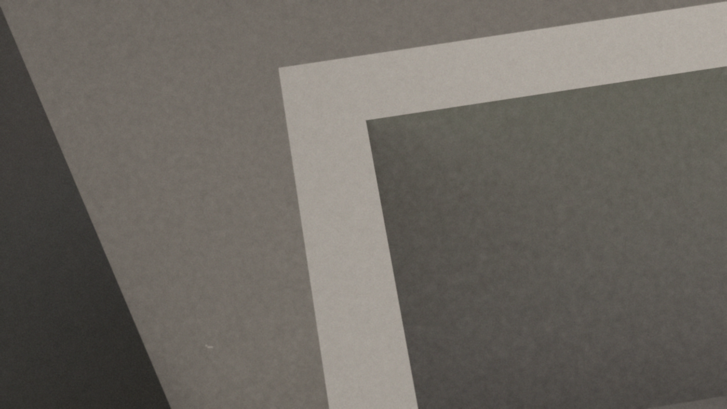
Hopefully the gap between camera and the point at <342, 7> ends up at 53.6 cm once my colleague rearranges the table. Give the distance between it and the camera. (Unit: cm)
47.8 cm

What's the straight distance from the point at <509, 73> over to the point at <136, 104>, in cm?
22.7 cm

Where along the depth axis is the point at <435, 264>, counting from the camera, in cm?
30.6 cm

